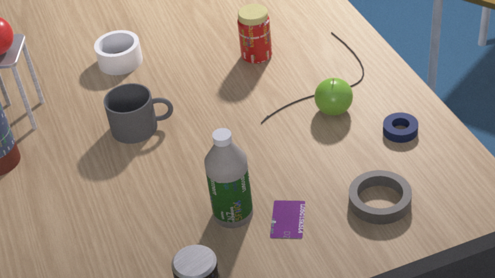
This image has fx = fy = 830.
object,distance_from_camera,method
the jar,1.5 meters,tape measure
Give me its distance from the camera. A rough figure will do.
1.5 meters.

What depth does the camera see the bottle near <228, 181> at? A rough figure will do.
Roughly 1.2 meters.

